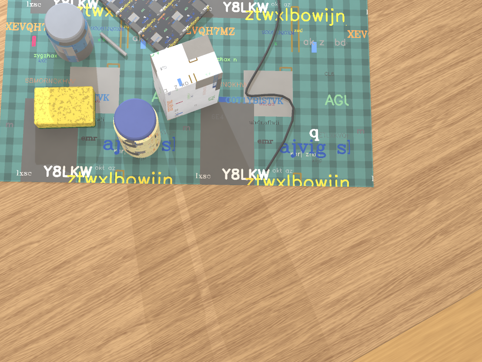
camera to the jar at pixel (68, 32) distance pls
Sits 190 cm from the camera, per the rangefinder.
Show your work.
Distance = 190.0 cm, as given
Answer: 190.0 cm
